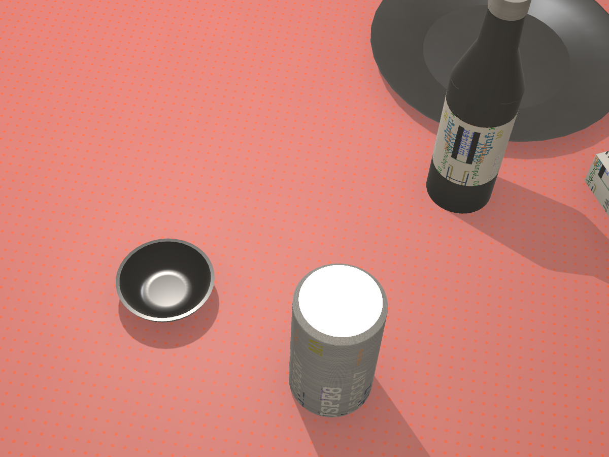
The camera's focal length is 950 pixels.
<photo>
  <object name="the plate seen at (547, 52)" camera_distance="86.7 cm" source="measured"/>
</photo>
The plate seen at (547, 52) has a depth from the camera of 86.7 cm.
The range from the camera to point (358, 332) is 56.7 cm.
